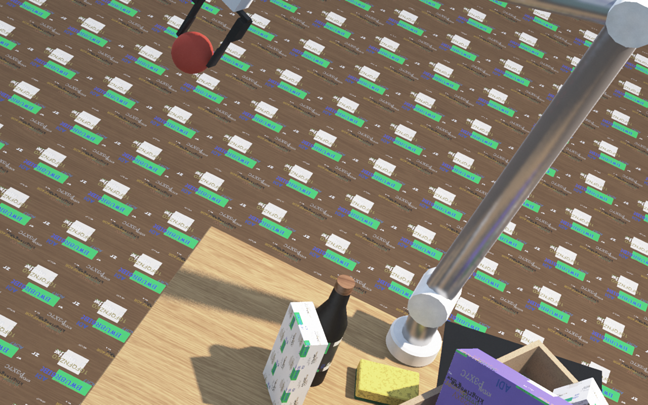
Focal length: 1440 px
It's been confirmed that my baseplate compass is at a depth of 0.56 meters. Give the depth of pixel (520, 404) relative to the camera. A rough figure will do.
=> I'd say 2.2 meters.
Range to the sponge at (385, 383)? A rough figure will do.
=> That's 2.4 meters.
